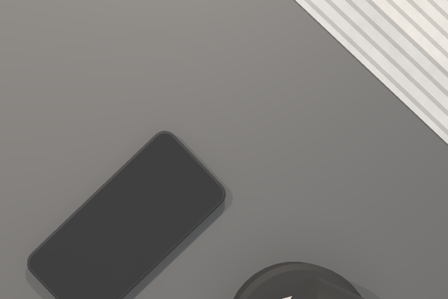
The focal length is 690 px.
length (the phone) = 142 mm.
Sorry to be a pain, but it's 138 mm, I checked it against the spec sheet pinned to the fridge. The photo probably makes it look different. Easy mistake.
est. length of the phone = 138 mm.
